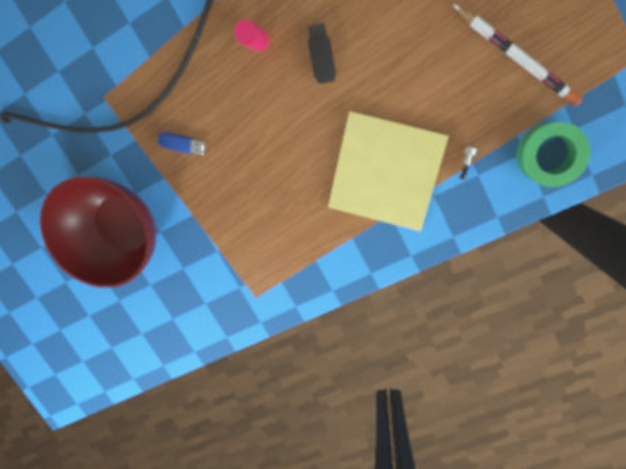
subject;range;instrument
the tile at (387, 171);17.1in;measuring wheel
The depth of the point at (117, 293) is 22.8in.
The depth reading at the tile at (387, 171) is 17.1in.
